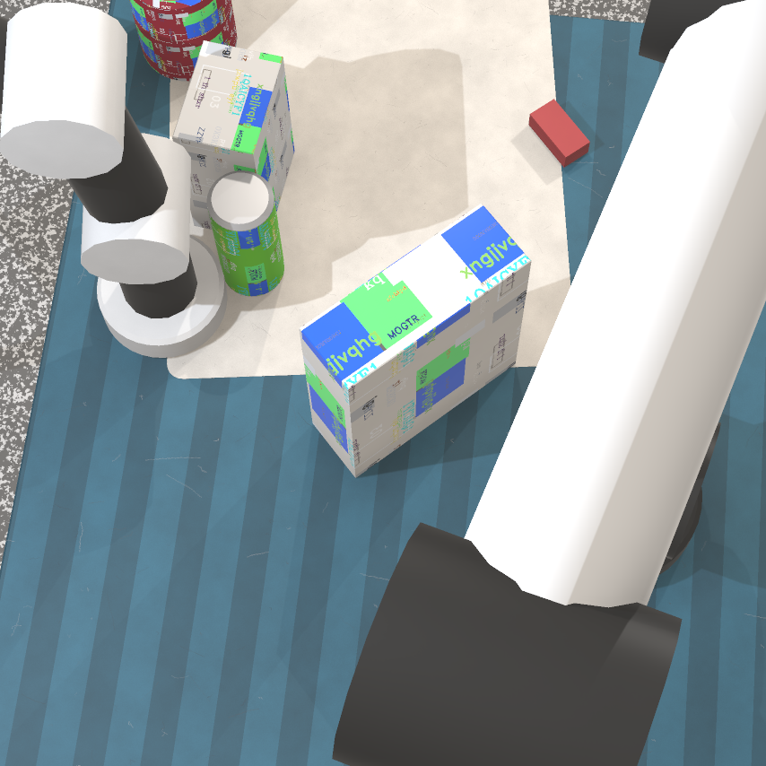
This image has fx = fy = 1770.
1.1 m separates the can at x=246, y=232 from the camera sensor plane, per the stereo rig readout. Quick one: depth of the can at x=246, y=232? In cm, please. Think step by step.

Depth = 110.0 cm (your figure)
Answer: 110.0 cm
